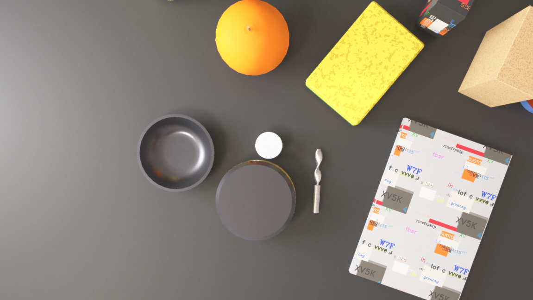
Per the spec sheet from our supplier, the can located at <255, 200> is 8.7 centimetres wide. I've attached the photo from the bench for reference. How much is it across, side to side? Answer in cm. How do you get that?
Actual size = 8.7 cm (given)
No estimate is needed, so the answer is 8.7 cm.
